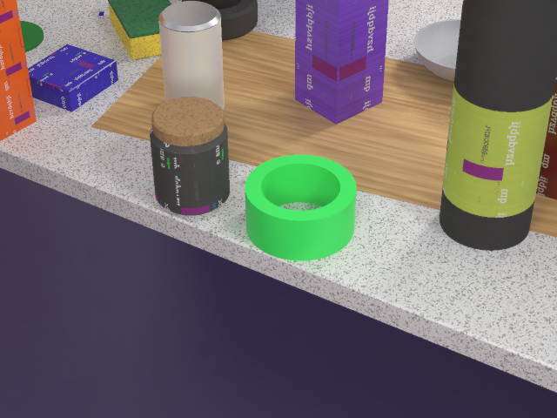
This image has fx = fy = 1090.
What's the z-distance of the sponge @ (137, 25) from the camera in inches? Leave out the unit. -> 52
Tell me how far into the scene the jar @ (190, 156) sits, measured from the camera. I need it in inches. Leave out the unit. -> 40.6
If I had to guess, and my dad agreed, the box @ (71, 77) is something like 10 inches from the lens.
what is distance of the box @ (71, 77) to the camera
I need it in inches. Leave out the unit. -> 48.9
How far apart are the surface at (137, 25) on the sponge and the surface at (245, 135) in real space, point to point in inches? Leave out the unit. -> 9.2
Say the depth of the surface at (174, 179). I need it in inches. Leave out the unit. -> 41.4
